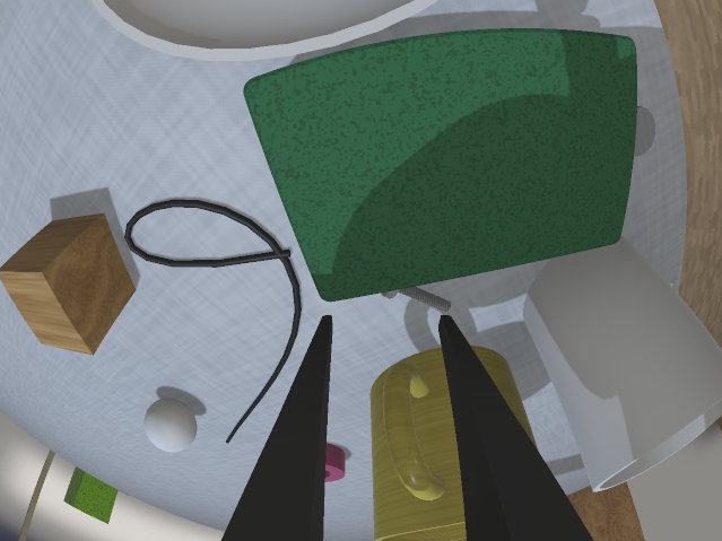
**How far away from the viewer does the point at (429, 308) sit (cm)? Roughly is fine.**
14 centimetres

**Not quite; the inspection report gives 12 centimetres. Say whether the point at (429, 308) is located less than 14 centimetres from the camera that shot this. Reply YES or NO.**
YES

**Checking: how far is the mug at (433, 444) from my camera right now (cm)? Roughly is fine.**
10 centimetres

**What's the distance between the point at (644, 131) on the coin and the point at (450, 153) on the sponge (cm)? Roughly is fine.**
8 centimetres

